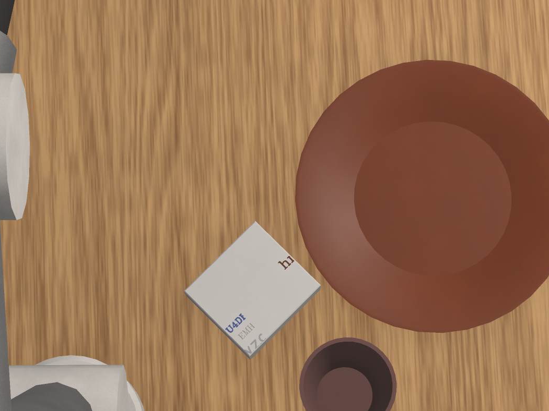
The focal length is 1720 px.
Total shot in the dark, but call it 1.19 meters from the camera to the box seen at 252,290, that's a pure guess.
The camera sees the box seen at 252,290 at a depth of 1.32 meters.
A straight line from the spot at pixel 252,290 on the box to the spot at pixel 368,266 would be 0.09 meters long.
